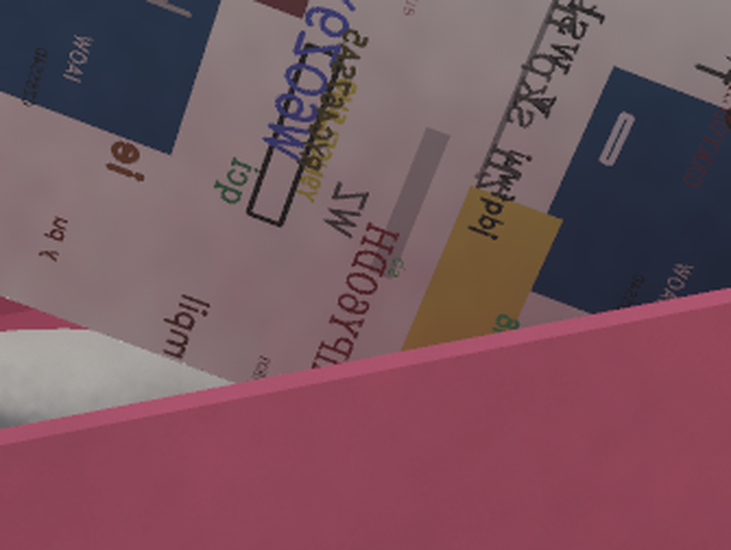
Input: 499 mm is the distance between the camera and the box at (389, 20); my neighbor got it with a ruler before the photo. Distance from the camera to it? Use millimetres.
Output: 499
